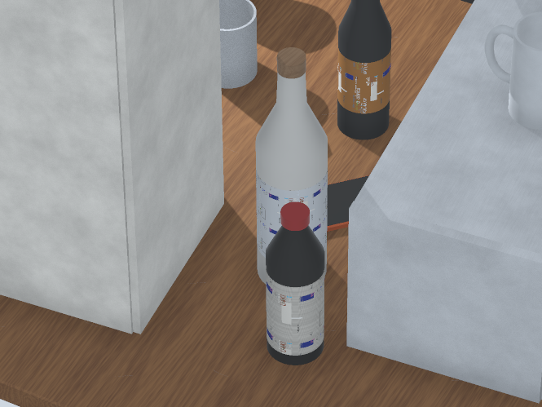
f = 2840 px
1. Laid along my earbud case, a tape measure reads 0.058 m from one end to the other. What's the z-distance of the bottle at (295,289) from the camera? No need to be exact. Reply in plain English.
I'd say 2.9 m.
